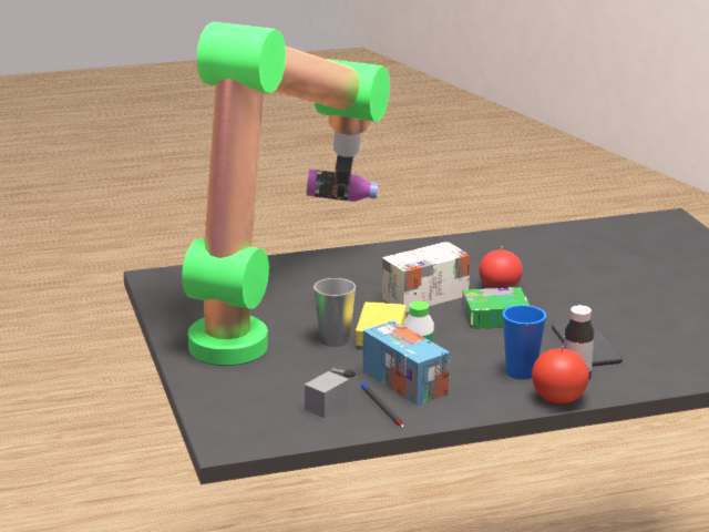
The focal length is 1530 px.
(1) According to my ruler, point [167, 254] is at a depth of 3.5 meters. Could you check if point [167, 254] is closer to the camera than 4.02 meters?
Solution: yes
